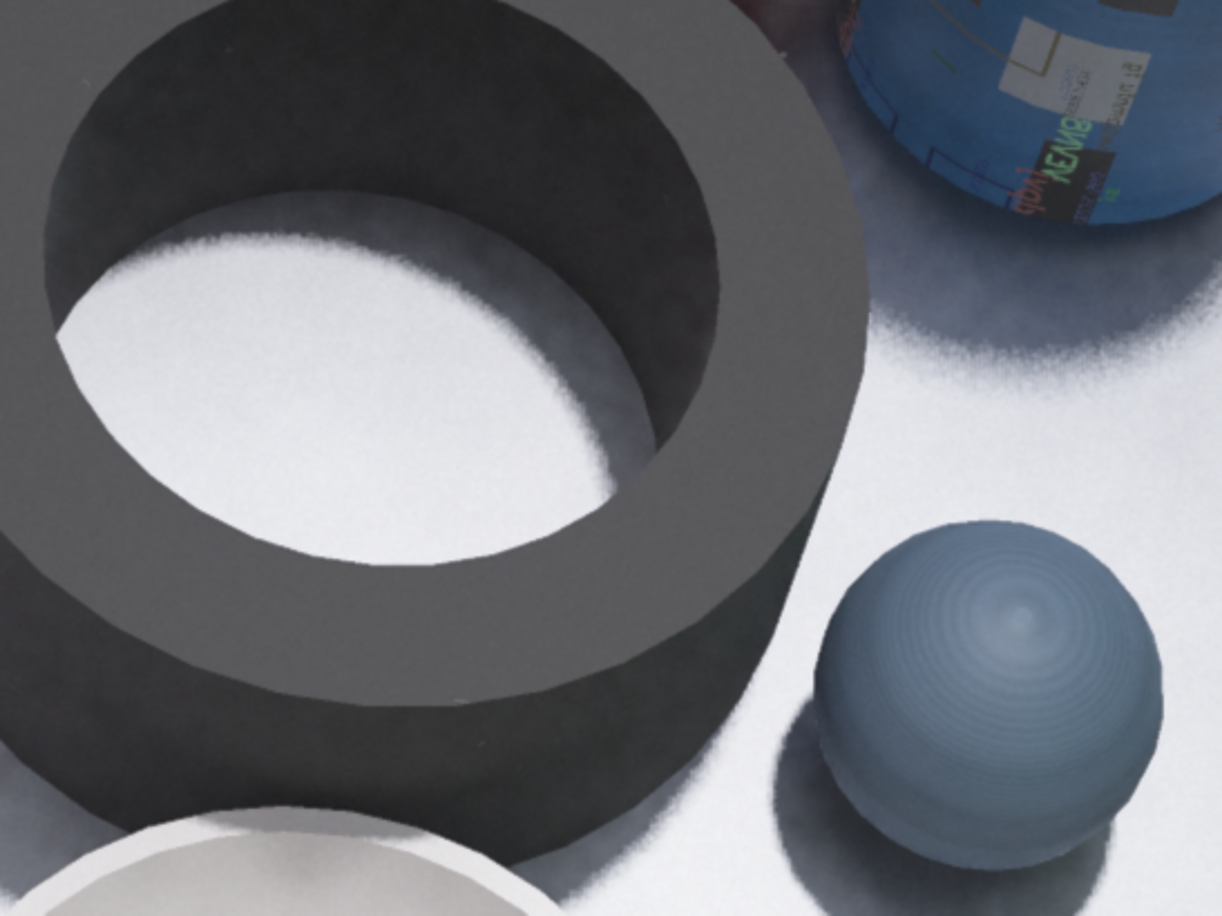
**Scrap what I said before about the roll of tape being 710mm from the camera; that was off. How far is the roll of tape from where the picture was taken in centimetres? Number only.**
66.7

